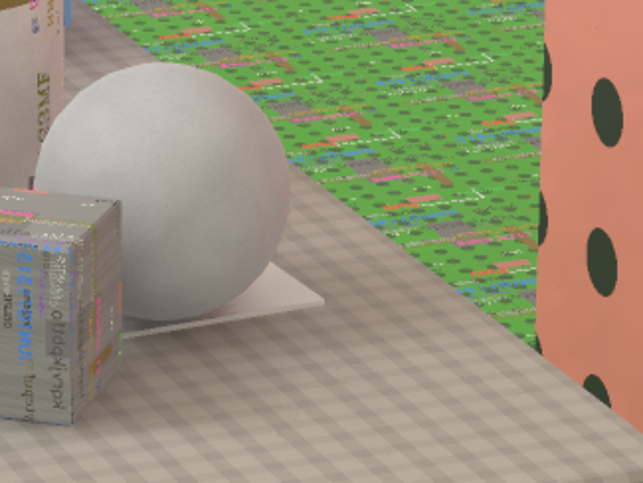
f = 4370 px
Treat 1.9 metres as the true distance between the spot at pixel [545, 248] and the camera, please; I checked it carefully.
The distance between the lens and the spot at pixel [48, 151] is 1.287 metres.
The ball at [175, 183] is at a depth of 1.265 metres.
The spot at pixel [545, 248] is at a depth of 1.9 metres.
